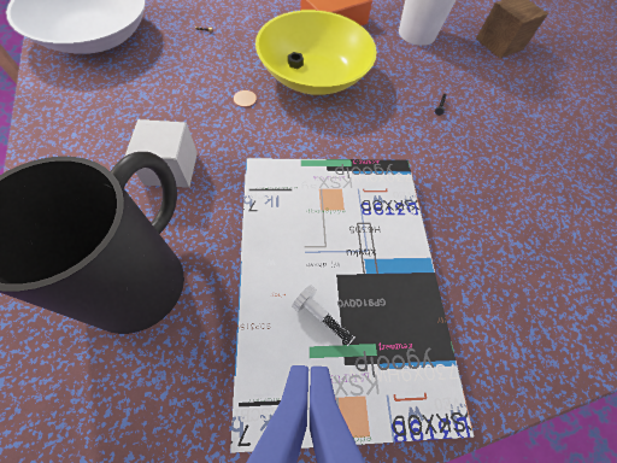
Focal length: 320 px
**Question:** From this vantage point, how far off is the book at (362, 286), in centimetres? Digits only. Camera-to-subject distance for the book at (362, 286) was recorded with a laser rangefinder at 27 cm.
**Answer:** 27

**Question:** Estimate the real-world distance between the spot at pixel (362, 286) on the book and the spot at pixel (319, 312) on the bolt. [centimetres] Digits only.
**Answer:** 4.9

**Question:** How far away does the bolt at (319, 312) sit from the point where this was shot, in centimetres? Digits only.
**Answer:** 24.2

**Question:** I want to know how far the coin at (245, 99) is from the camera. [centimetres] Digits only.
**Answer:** 39.2

